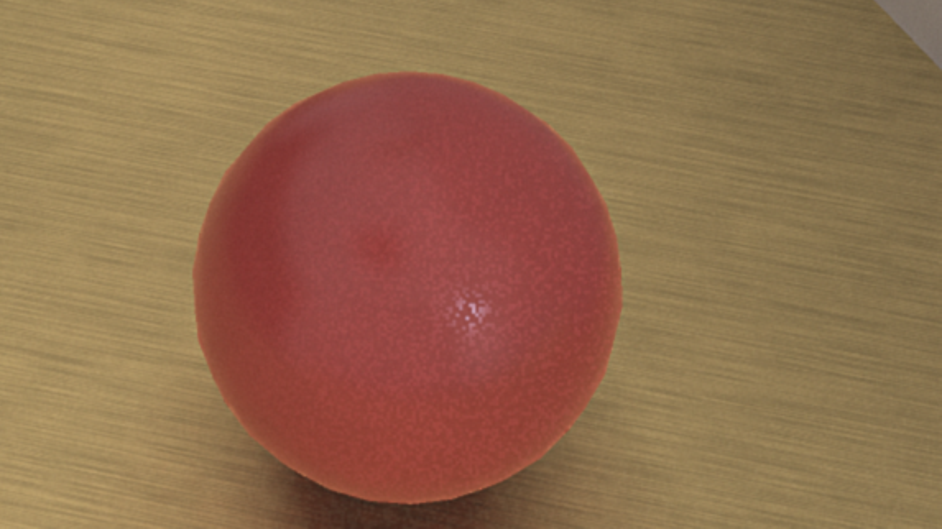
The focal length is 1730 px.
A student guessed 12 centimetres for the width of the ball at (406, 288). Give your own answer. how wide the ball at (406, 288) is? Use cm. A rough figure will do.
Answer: I'd say 6 centimetres.
